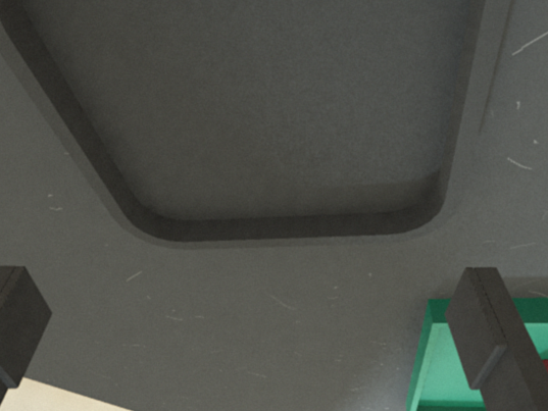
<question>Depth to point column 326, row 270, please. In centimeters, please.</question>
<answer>25.5 cm.</answer>
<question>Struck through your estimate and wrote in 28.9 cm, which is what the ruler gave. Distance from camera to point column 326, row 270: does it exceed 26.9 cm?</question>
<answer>Yes.</answer>
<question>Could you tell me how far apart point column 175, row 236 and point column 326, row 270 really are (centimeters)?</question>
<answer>10.4 cm.</answer>
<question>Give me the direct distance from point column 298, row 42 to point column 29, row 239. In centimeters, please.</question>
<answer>22.6 cm.</answer>
